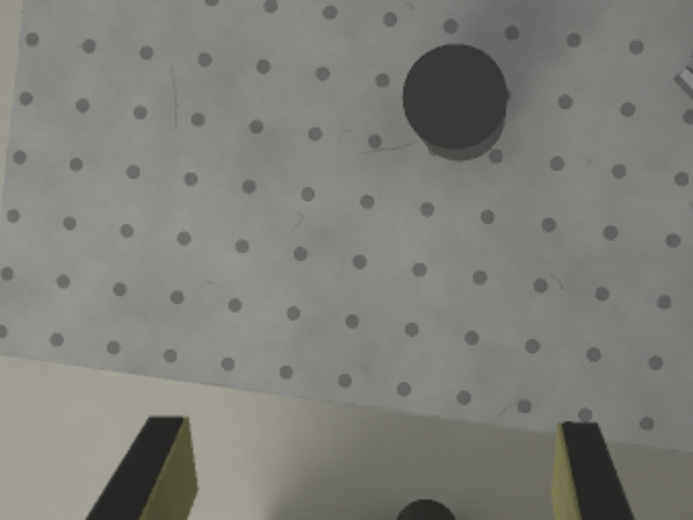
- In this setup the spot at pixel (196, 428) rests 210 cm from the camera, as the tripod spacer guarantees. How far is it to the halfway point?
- 105 cm
